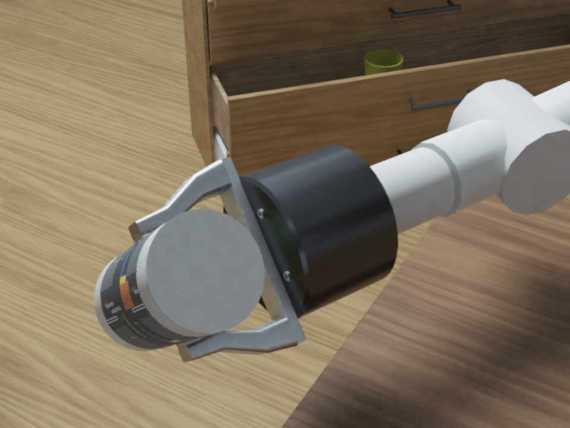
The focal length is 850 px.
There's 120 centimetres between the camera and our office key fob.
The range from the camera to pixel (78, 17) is 240.4 centimetres.
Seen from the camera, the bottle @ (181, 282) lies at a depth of 35.2 centimetres.
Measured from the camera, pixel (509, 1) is 171 centimetres away.
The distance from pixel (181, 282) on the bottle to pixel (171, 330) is 2.3 centimetres.
